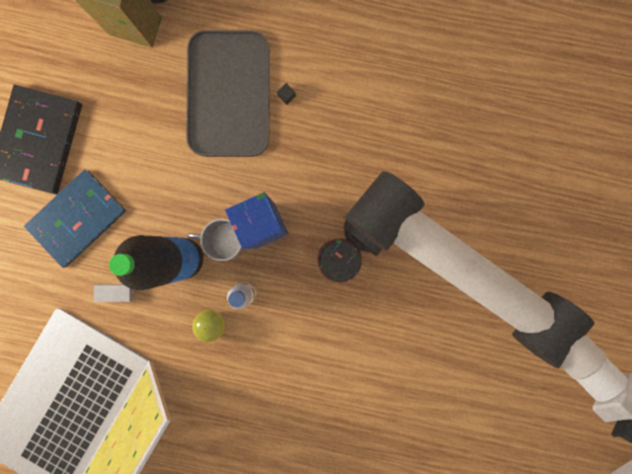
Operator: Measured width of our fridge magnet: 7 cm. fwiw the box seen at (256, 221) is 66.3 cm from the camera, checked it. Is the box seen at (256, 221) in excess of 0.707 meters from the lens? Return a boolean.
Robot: False
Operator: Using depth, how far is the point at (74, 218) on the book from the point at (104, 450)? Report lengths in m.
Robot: 0.417 meters.
